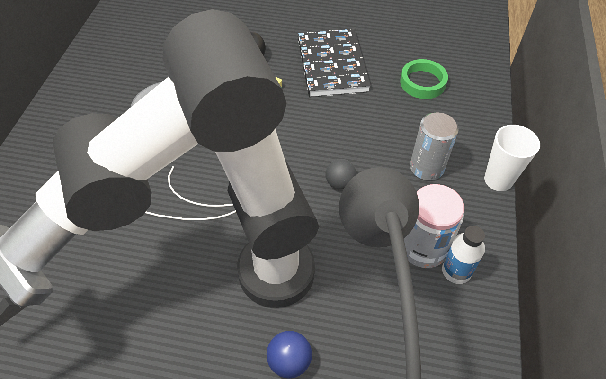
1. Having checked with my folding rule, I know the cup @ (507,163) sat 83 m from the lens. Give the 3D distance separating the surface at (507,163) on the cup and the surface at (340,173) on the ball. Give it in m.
About 0.289 m
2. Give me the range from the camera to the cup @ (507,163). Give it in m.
About 0.956 m, going by the photo. Is 83 m a typo?
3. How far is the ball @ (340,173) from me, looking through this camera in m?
About 0.987 m
